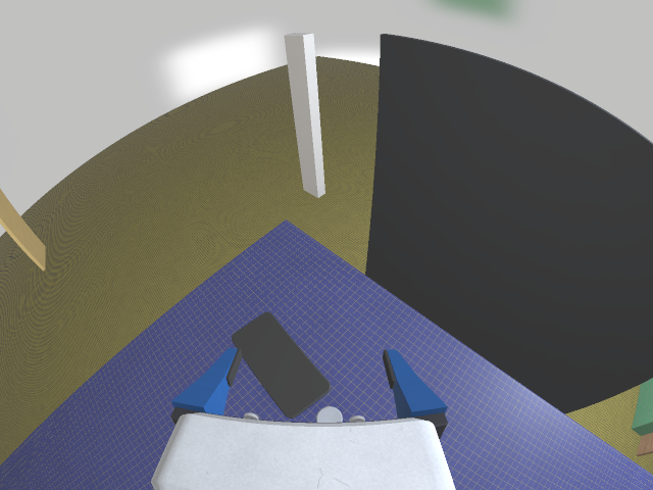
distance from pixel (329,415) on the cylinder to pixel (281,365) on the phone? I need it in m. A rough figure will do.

0.1 m

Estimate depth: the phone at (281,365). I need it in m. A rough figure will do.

0.36 m

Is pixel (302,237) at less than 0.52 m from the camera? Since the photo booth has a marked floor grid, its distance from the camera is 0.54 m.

no

